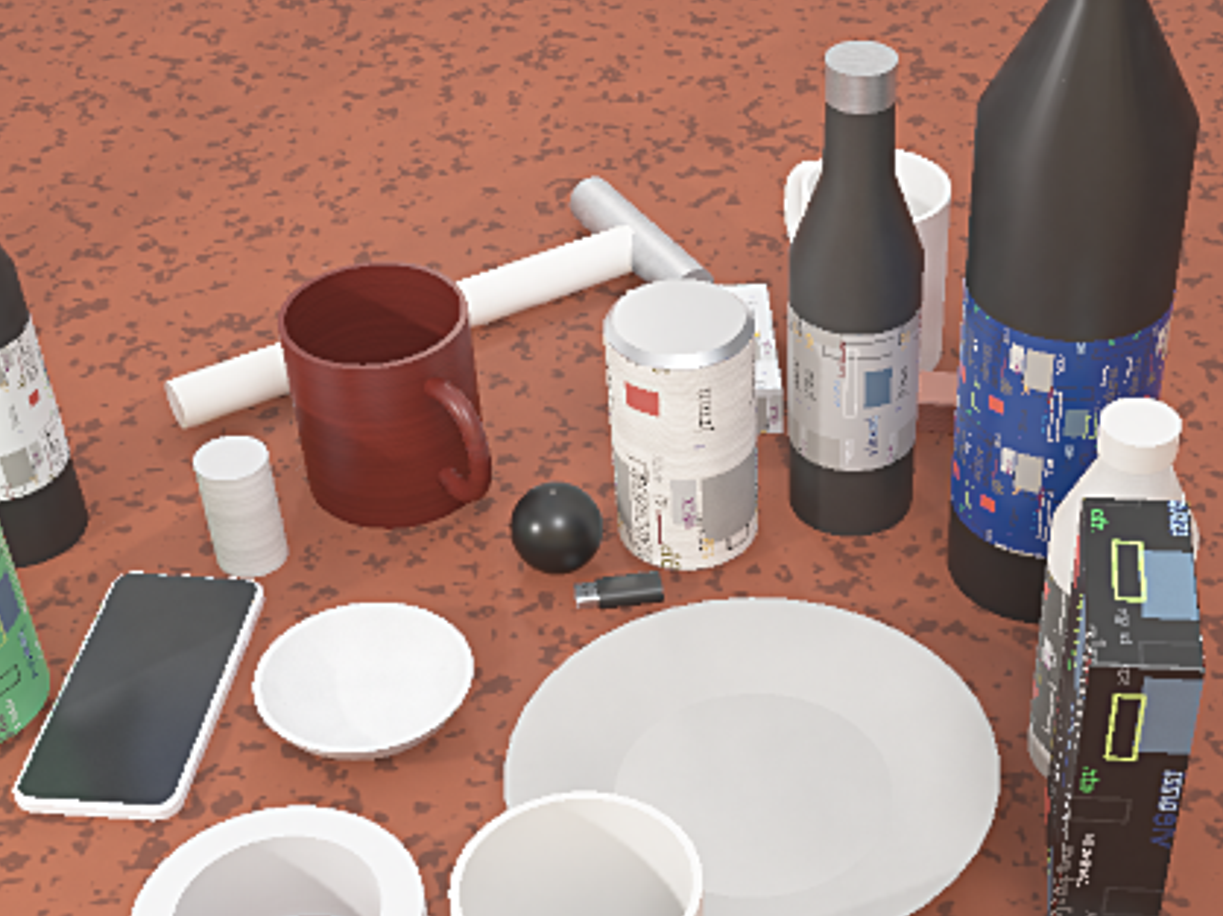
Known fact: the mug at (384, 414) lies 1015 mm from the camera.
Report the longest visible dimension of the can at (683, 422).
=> 138 mm
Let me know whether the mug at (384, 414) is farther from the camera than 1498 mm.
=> No
